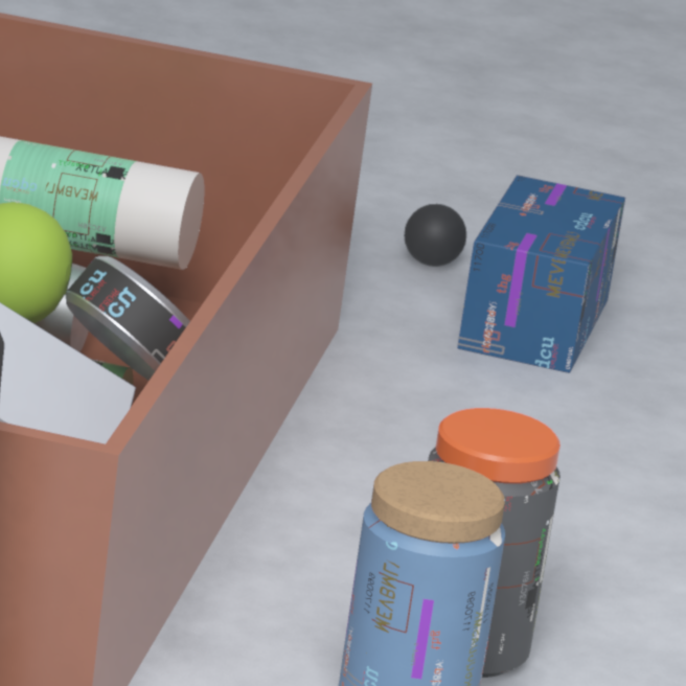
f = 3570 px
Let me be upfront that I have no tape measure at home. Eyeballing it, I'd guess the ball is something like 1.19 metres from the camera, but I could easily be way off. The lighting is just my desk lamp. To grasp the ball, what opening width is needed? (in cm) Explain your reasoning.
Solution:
Distance from the camera ≈ 241.9 cm
Endpoints: (404, 235), (466, 235)
Span in pixels = 466 - 404 = 62 px
Actual span = distance from the camera × span in pixels / focal length = 241.9 × 62 / 3570 = 4.2 cm
